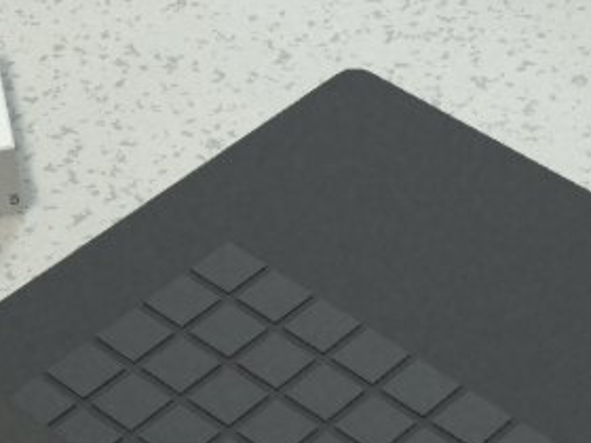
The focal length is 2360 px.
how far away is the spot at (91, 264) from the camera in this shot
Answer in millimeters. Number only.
706
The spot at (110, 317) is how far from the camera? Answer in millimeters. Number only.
688
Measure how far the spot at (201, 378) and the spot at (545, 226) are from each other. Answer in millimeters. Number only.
119
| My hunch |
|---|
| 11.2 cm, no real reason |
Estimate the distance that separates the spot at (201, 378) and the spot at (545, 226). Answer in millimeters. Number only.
119
